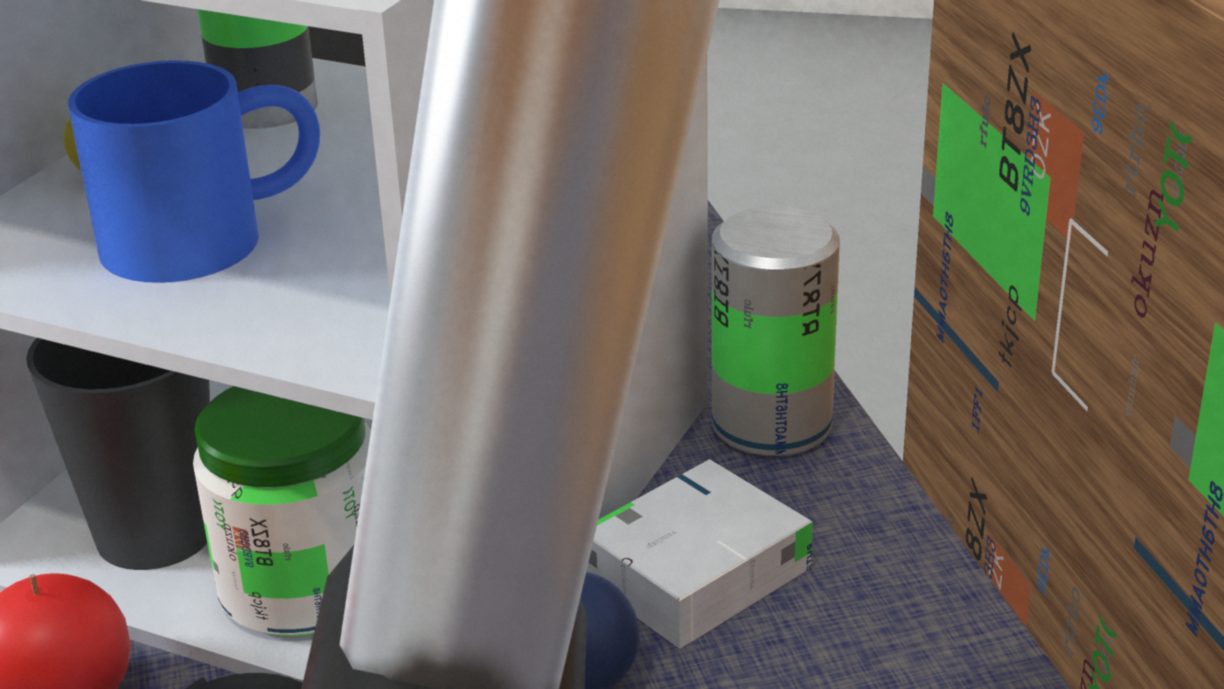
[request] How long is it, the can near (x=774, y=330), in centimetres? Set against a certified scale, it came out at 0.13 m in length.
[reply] 13
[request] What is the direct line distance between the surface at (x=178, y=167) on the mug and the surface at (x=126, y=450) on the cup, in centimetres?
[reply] 14.5
